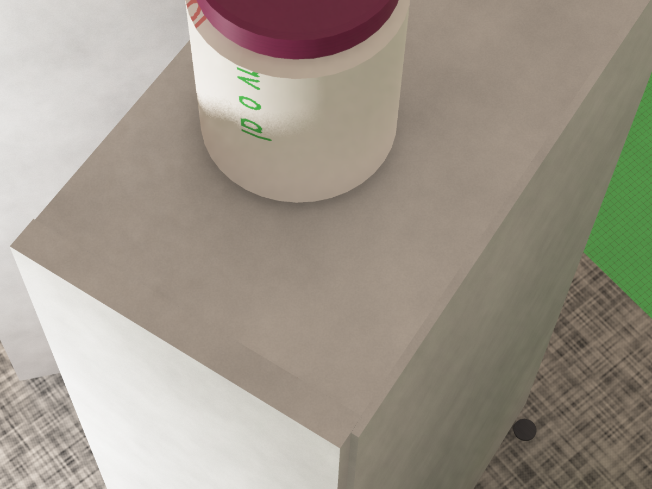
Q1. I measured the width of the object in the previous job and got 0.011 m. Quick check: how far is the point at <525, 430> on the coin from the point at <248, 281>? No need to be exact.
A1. 0.7 m

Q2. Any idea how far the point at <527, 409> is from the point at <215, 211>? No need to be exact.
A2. 0.71 m

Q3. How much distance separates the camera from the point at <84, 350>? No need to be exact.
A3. 0.61 m

